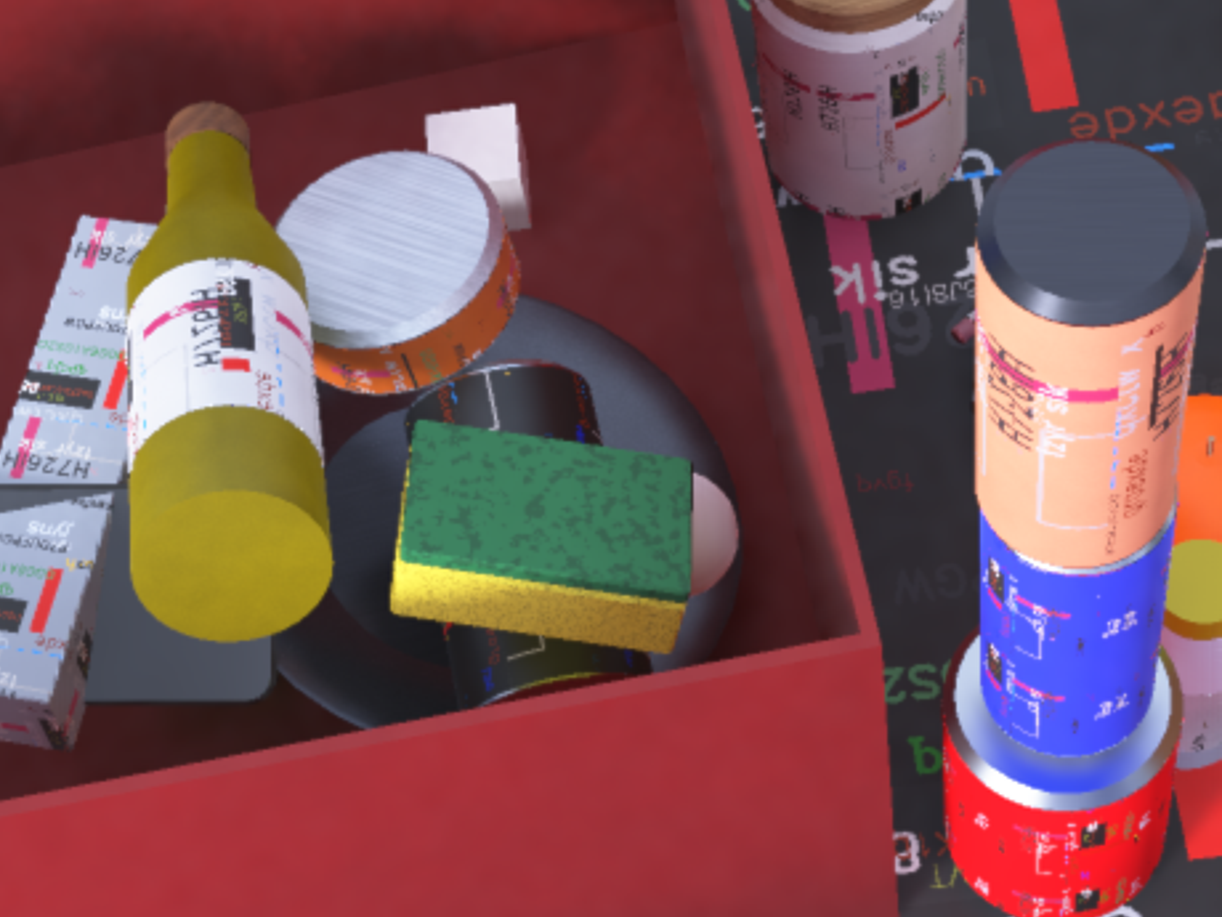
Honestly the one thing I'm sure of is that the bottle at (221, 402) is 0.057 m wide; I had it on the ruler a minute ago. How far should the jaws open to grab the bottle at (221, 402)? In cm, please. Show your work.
Physical size = 5.7 cm (your figure)
So the width is 5.7 cm.
